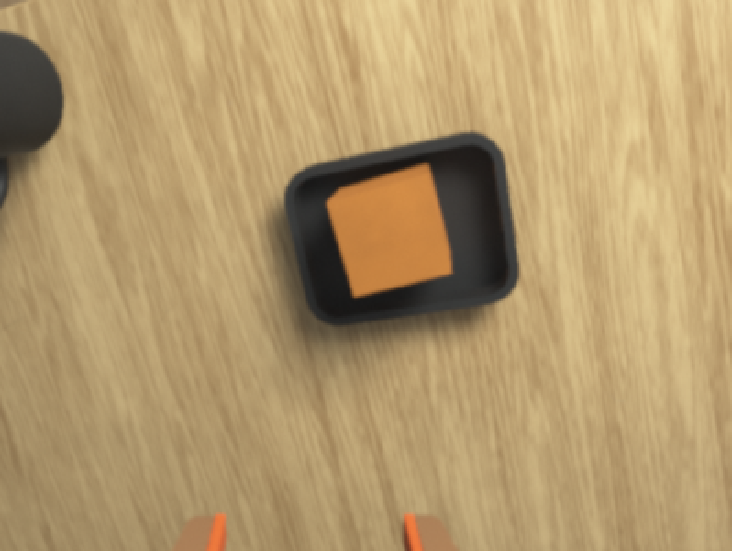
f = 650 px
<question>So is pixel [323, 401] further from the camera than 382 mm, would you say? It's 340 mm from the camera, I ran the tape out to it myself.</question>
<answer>no</answer>
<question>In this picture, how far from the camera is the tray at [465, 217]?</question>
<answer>305 mm</answer>
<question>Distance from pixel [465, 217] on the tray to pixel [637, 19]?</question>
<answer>103 mm</answer>
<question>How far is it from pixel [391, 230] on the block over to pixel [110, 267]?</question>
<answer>160 mm</answer>
